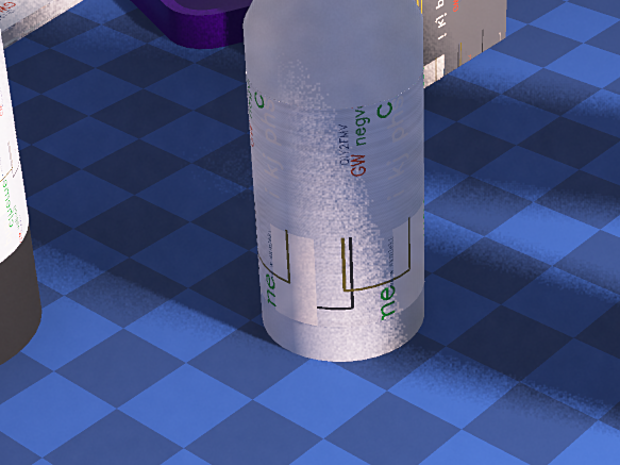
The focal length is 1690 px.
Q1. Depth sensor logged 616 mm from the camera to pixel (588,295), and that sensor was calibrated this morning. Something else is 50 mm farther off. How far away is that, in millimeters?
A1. 666

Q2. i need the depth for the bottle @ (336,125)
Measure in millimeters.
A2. 538

